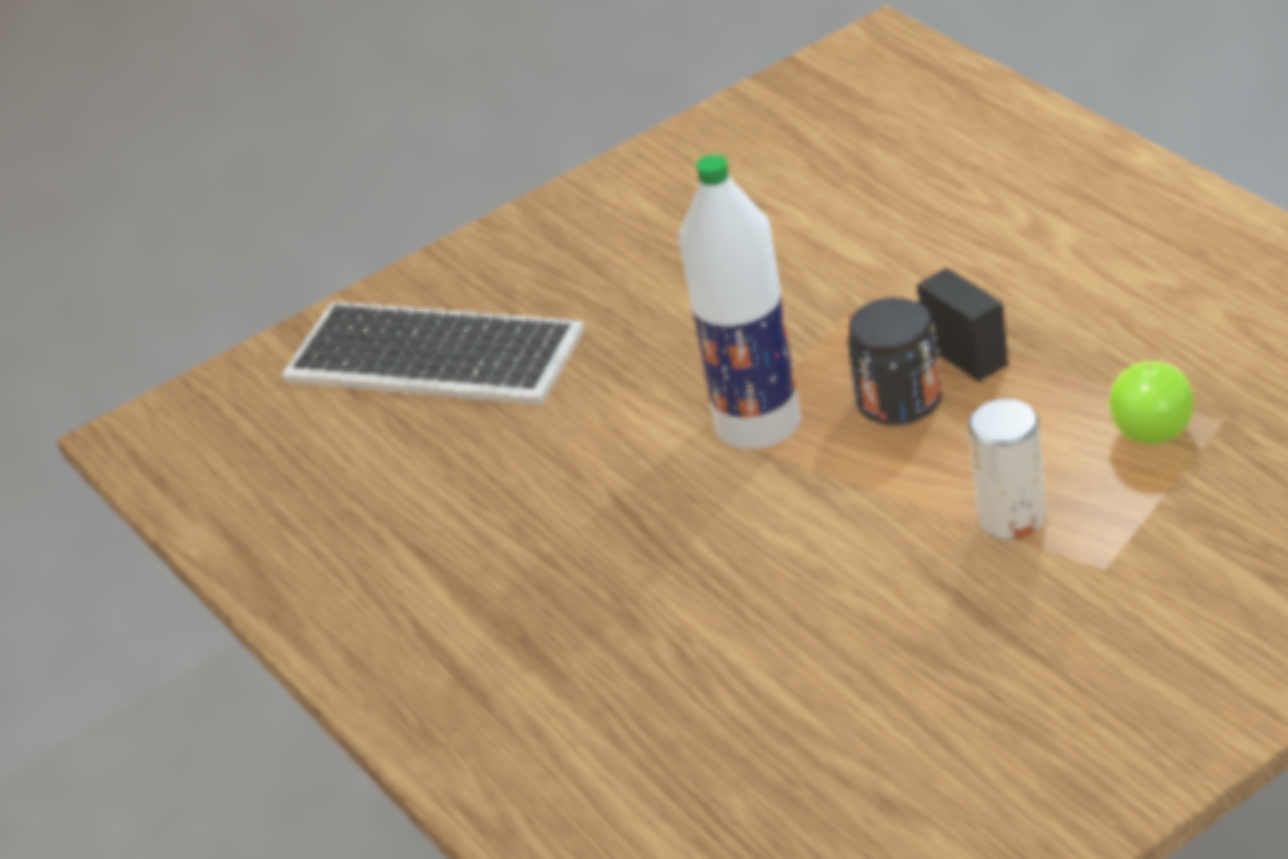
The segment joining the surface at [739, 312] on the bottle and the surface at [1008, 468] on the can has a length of 1 ft.
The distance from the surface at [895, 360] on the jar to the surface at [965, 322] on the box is 0.3 ft.
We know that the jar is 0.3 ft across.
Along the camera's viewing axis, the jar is 8.8 ft out.
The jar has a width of 0.3 ft.
